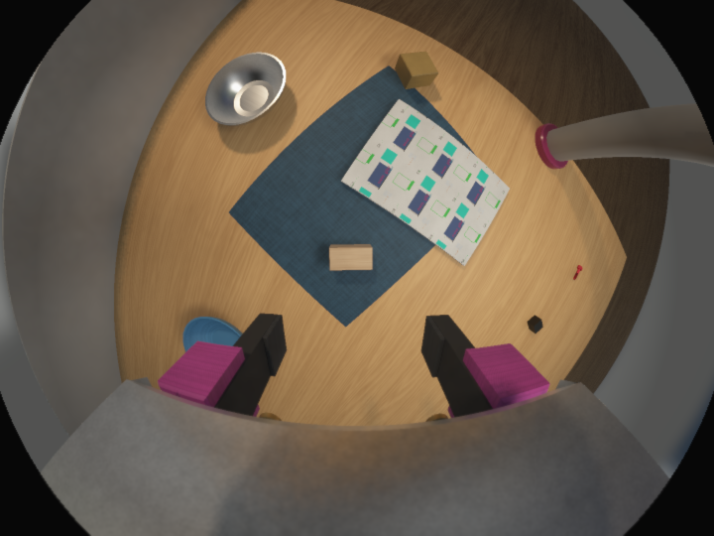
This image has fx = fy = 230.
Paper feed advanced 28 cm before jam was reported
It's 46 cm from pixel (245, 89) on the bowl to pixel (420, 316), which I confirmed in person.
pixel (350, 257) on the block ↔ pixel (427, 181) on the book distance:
15.2 cm.
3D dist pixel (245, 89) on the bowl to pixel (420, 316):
46 cm.
